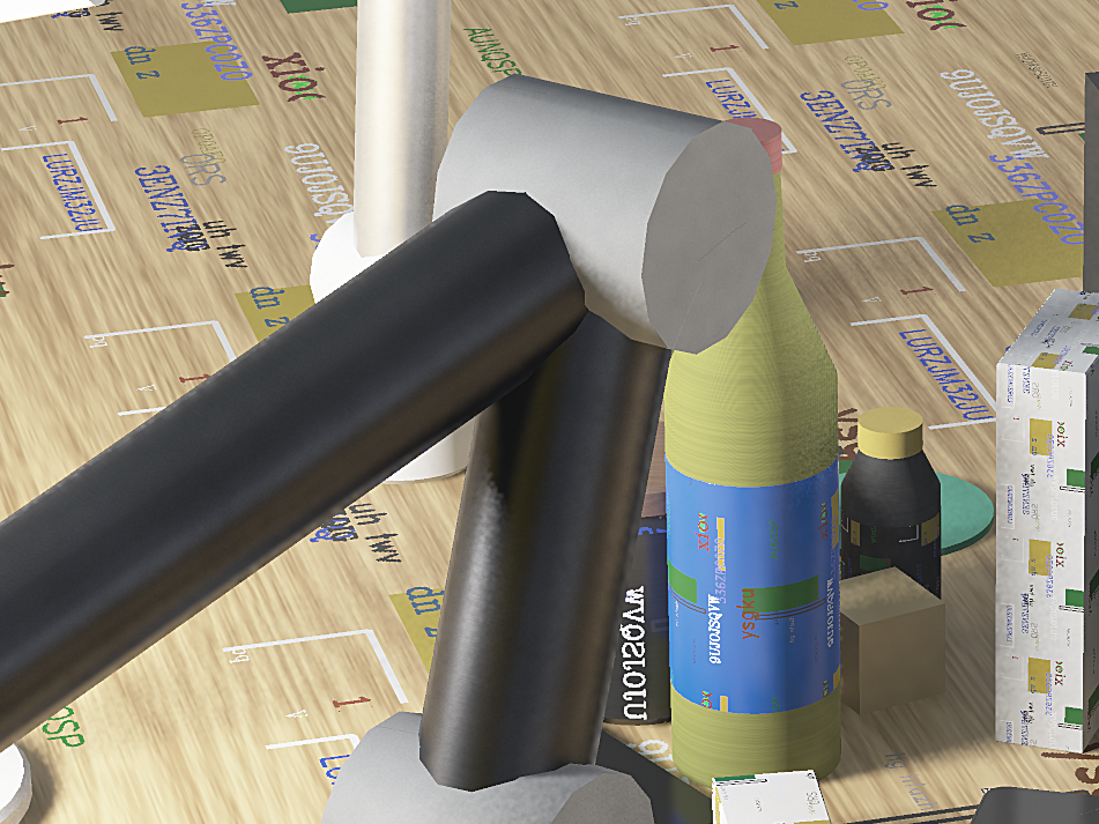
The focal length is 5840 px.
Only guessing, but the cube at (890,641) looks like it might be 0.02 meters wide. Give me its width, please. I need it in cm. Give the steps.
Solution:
Depth ≈ 266.1 cm
Opposite edges: (840, 640), (944, 640)
Size in pixels = 944 - 840 = 104 px
Real size = depth × size in pixels / focal length = 266.1 × 104 / 5840 = 4.7 cm
